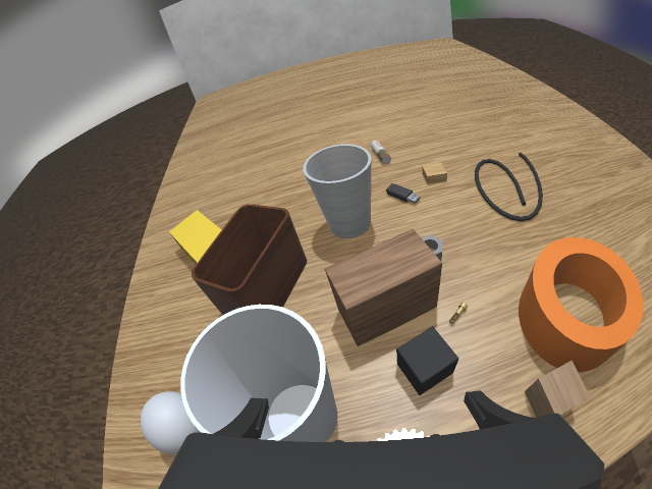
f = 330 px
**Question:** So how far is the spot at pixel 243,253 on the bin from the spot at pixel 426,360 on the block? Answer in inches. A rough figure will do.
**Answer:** 9 in

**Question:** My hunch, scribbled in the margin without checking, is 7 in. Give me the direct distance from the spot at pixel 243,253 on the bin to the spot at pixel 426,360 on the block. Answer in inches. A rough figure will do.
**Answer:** 9 in

